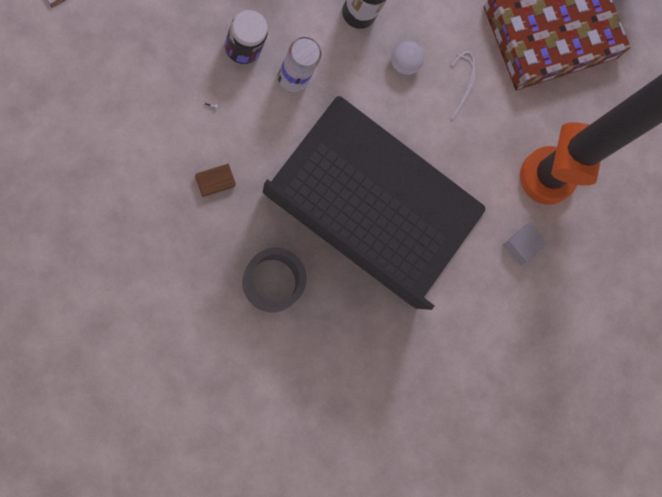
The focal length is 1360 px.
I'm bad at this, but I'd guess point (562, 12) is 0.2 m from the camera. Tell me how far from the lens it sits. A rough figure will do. ~2.3 m
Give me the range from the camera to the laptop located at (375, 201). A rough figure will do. ~2.3 m
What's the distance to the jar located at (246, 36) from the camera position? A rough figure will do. ~2.2 m
